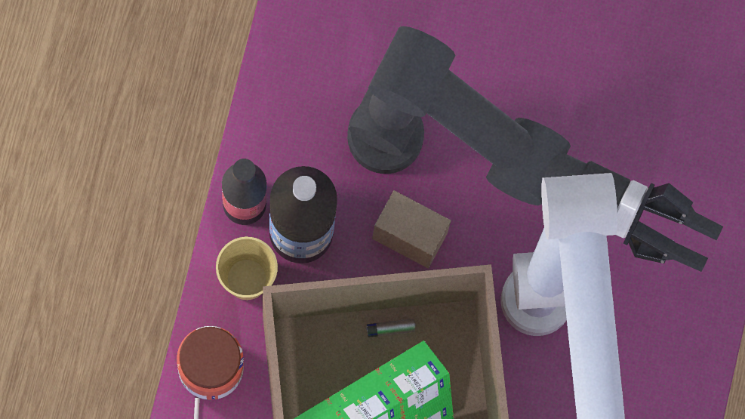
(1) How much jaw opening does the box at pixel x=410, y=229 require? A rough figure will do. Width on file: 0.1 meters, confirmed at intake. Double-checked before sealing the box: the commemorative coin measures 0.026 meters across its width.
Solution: 0.1 meters
